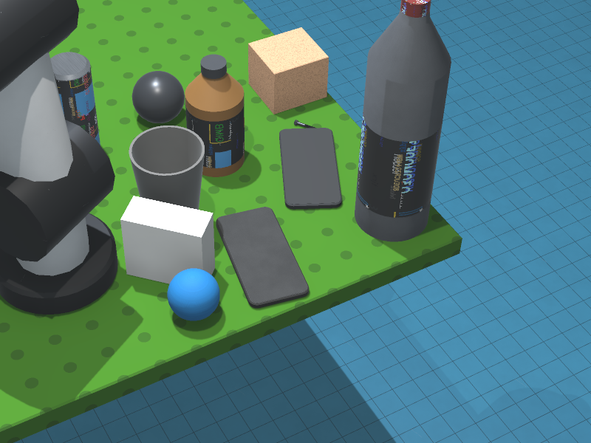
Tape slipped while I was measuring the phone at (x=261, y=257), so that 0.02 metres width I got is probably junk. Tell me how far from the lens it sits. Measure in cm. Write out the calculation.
Real size ≈ 7.1 cm
Opposite edges: (234, 268), (289, 245)
Size in the image = √((289 − 234)² + (268 − 245)²) = 60 px
Focal length ≈ 1160 px
Distance = focal length × real size / size in the image = 1160 × 7.1 / 60 = 137.3 cm
